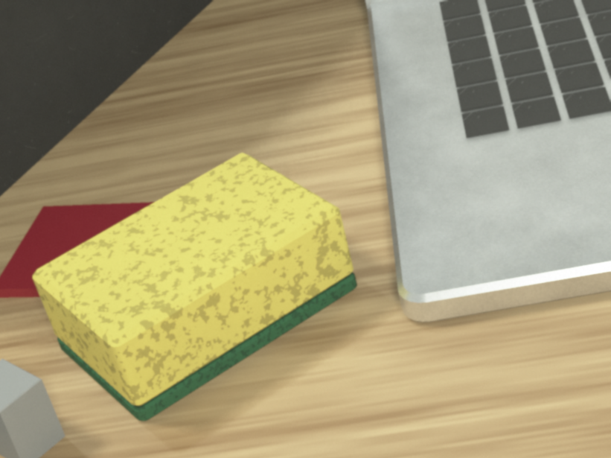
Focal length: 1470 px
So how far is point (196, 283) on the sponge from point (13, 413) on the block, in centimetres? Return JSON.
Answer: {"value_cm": 7.1}
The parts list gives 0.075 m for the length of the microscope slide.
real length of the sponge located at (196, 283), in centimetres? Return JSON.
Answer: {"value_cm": 10.5}
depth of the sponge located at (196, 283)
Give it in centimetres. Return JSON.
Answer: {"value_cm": 47}
